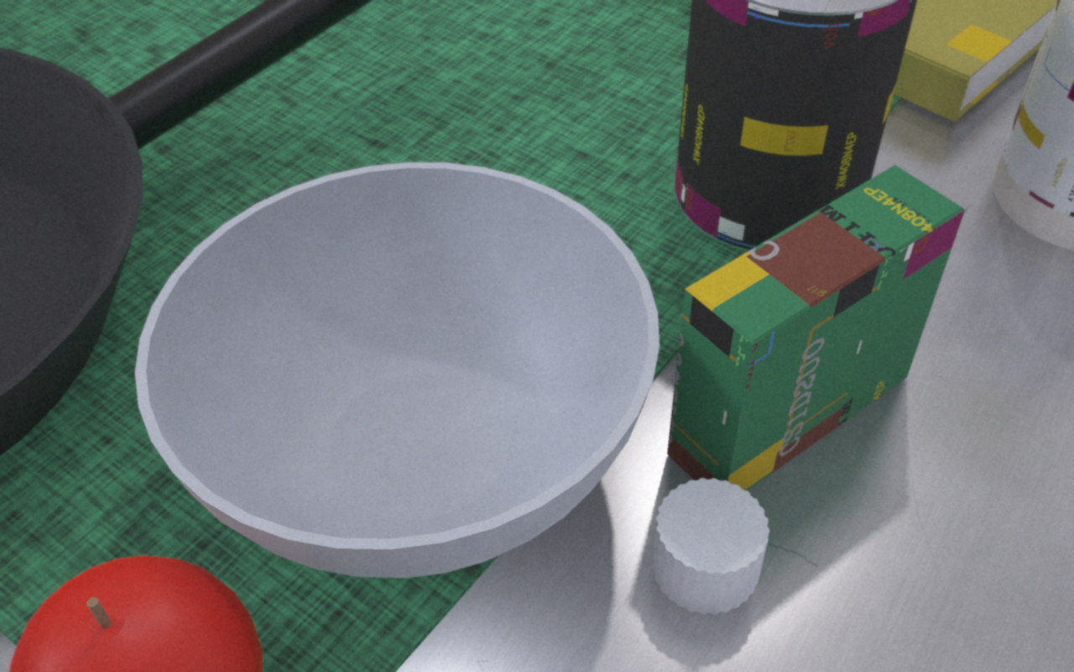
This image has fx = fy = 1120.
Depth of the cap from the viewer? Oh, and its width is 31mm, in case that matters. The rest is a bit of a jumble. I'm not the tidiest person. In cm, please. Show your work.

Physical size = 3.1 cm (given)
Edge pixels: (653, 540), (764, 552)
Size in the image = √((764 - 653)² + (552 - 540)²) = 112 px
Depth = focal length · physical size / size in the image = 1120 · 3.1 / 112 = 31.0 cm
